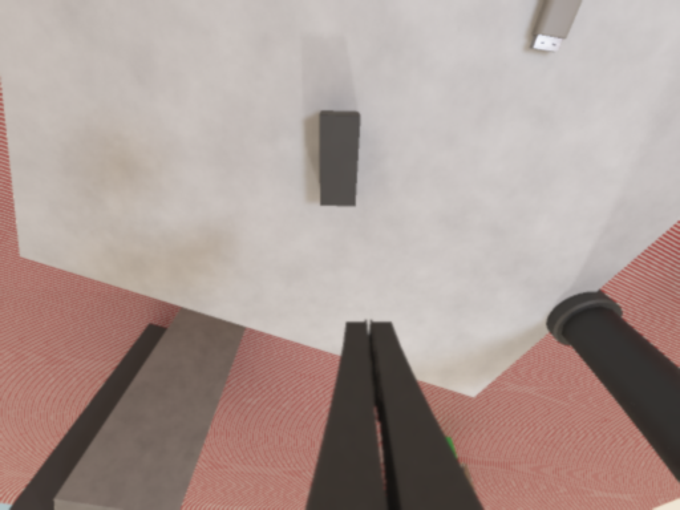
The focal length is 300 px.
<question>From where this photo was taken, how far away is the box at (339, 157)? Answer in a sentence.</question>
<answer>The box at (339, 157) is at a depth of 27.7 cm.</answer>
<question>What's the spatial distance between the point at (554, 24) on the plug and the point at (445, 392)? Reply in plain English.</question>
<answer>Straight-line distance, the point at (554, 24) on the plug to the point at (445, 392): 213.8 cm.</answer>
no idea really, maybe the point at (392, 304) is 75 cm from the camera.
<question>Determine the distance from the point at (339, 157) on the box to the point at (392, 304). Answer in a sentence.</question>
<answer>The direct distance between the point at (339, 157) on the box and the point at (392, 304) works out to 22.7 cm.</answer>
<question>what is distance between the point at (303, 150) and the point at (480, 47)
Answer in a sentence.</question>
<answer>The Euclidean distance from the point at (303, 150) to the point at (480, 47) measures 18.5 cm.</answer>
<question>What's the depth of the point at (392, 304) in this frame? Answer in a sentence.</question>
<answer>The z-distance from the camera to the point at (392, 304) is 41.8 cm.</answer>
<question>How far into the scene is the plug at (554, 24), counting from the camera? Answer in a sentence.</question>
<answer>Relative to the camera, the plug at (554, 24) sits at a depth of 24.5 cm.</answer>
